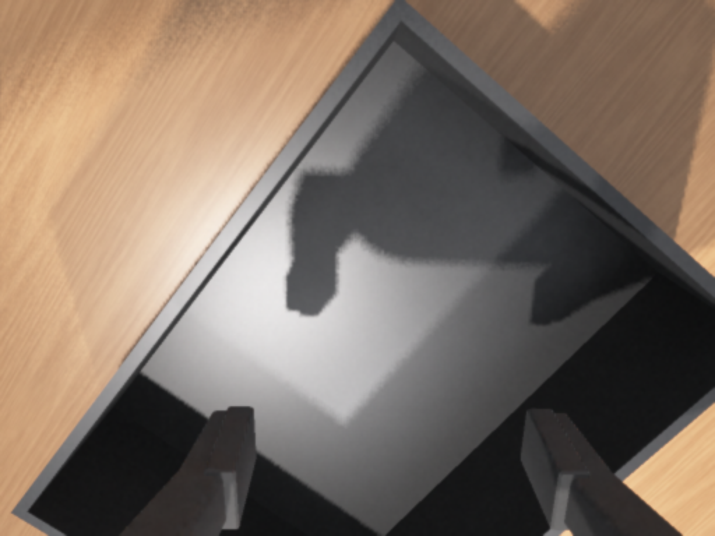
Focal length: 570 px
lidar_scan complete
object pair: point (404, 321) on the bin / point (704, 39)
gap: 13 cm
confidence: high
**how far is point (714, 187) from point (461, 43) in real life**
~9.7 cm

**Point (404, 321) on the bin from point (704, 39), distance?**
13 cm

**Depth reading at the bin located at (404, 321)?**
~20.2 cm

